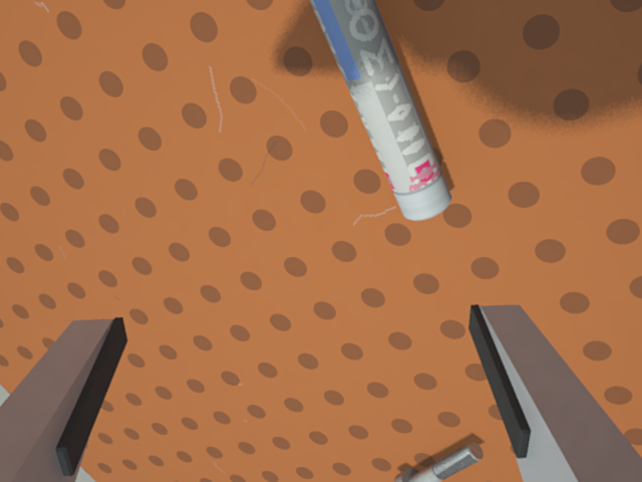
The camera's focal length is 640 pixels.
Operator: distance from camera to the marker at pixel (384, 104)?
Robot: The marker at pixel (384, 104) is at a depth of 183 mm.
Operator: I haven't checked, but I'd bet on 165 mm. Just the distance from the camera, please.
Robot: In camera coordinates, the marker at pixel (384, 104) has a depth of 183 mm.
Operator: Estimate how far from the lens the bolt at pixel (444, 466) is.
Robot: The bolt at pixel (444, 466) is at a depth of 276 mm.
